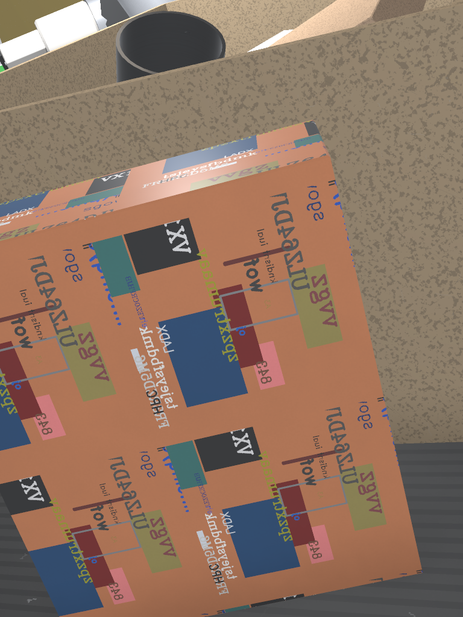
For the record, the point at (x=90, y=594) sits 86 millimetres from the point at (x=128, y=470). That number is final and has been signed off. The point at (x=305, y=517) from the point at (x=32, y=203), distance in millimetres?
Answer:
214 millimetres.
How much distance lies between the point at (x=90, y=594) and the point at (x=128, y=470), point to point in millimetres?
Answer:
86 millimetres.
